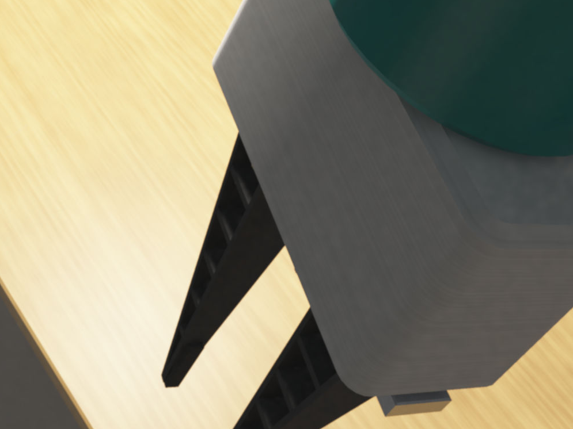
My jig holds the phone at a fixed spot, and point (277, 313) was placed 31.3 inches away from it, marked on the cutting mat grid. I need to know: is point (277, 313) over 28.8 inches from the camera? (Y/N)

Y.

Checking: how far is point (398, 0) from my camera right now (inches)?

8.6 inches.

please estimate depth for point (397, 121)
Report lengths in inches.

9.3 inches.

